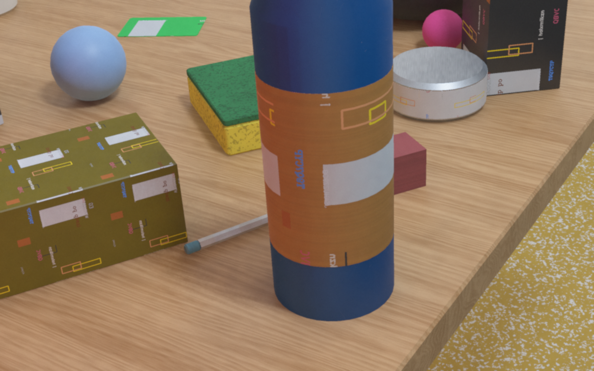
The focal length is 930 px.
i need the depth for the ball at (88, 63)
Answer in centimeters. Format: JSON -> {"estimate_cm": 80}
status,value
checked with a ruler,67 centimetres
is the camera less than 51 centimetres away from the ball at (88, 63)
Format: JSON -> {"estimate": false}
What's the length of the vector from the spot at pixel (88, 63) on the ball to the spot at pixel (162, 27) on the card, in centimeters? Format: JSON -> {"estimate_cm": 17}
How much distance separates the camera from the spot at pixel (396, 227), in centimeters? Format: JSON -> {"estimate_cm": 53}
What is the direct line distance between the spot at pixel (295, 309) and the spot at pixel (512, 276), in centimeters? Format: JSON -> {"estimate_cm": 92}
